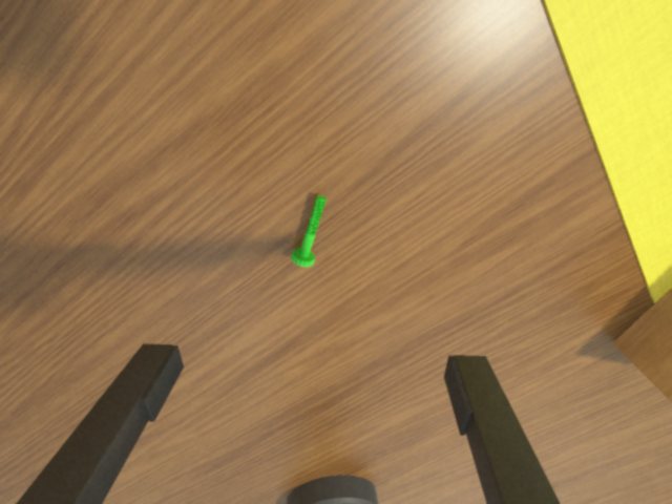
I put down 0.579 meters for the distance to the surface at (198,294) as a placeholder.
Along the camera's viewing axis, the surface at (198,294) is 0.193 meters out.
